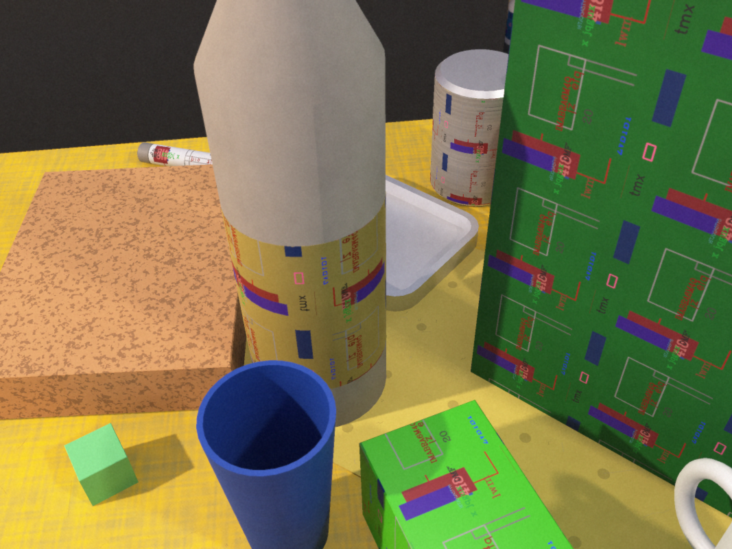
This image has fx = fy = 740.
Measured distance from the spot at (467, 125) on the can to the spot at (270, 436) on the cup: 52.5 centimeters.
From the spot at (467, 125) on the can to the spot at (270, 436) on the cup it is 52.5 centimeters.
